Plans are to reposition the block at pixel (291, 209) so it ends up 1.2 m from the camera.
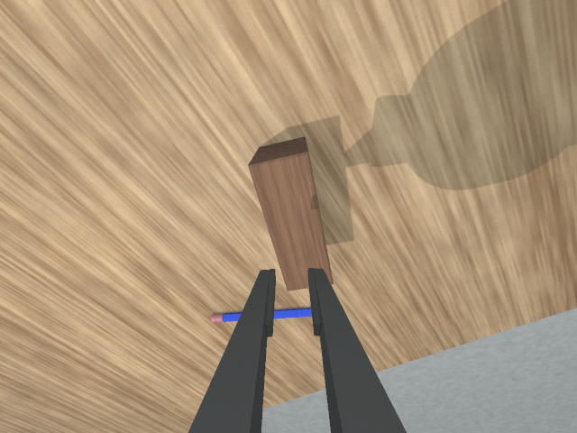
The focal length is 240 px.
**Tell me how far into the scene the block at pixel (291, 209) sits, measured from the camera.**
0.149 m

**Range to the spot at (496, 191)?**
0.195 m

